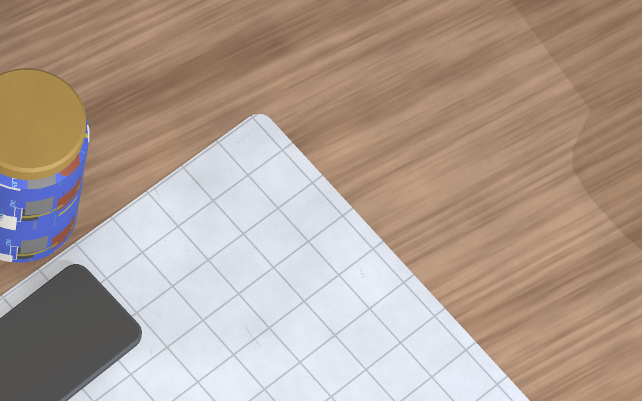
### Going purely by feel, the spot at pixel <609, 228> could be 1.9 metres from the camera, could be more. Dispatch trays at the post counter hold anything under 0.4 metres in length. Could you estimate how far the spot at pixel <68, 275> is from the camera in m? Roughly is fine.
The depth of the spot at pixel <68, 275> is 2 metres.

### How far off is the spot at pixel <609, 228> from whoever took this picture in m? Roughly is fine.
The distance between the lens and the spot at pixel <609, 228> is 2.1 metres.

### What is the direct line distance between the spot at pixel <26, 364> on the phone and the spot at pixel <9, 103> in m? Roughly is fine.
Taking depth into account, the spot at pixel <26, 364> on the phone and the spot at pixel <9, 103> are 0.2 metres apart.

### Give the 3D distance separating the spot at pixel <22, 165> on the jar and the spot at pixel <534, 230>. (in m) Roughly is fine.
The 3D distance between the spot at pixel <22, 165> on the jar and the spot at pixel <534, 230> comes to 0.4 metres.

